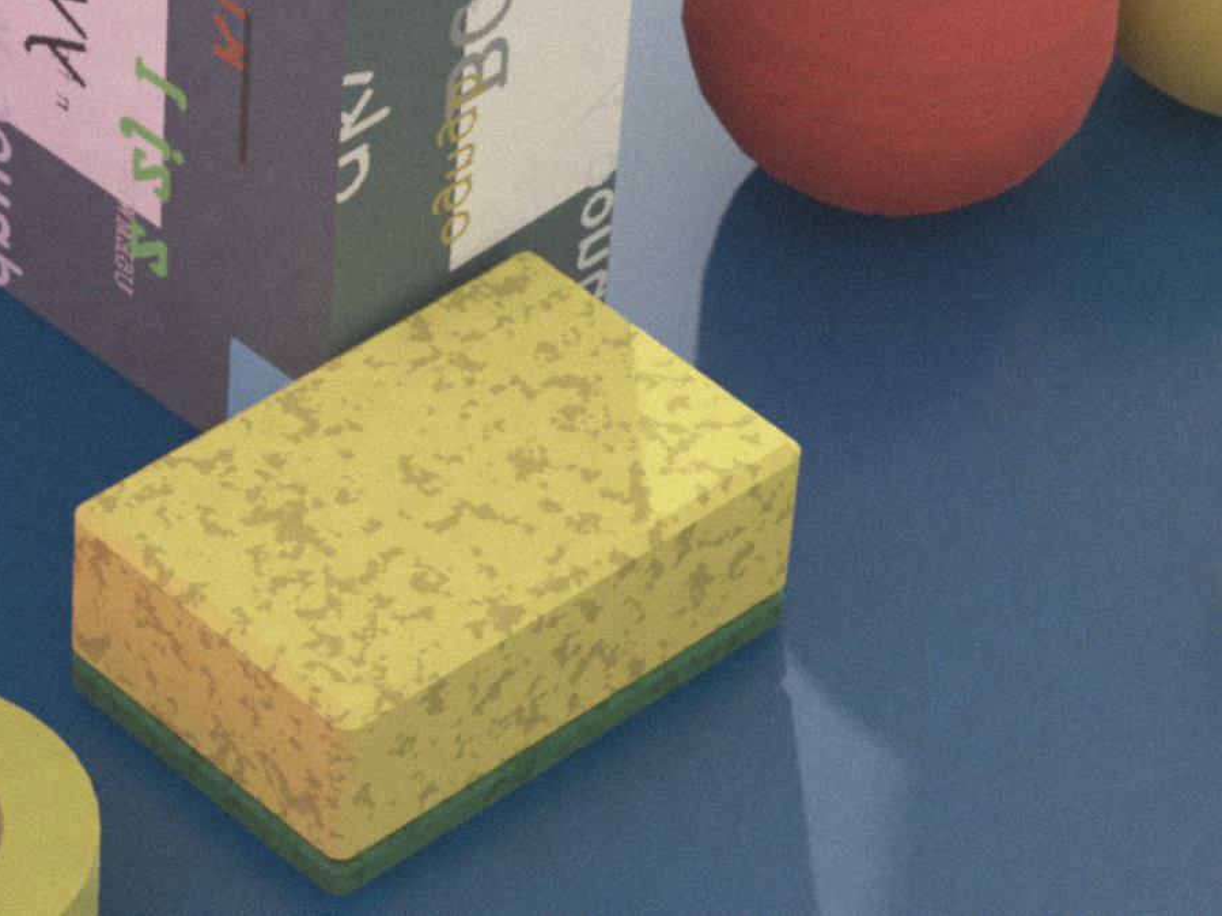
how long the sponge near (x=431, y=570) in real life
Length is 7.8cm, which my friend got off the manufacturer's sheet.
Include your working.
Real span = 7.8 cm (your figure)
So the length is 7.8 cm.
